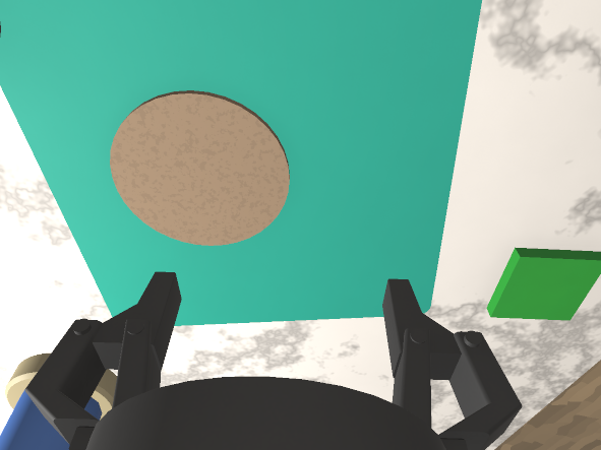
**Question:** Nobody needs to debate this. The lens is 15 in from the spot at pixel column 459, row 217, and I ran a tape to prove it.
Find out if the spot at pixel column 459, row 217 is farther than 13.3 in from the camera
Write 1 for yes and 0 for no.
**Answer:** 1

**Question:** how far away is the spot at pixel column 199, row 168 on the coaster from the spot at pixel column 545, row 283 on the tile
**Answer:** 12.6 in

